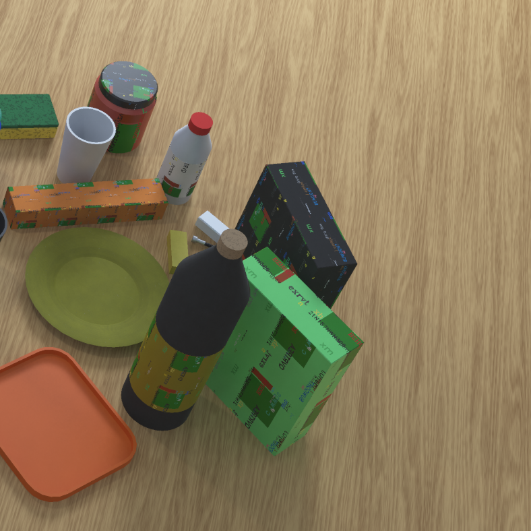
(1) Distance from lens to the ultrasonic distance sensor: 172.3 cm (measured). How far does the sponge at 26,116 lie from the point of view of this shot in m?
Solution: 2.15 m
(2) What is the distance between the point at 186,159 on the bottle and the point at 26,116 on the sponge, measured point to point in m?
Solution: 0.23 m
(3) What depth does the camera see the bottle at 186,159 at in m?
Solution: 2.08 m
